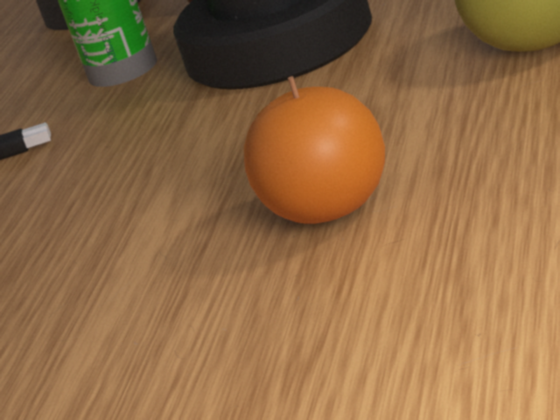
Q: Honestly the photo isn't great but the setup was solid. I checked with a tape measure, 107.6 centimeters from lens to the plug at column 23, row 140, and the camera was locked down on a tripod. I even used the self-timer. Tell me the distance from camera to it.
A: 107.6 centimeters
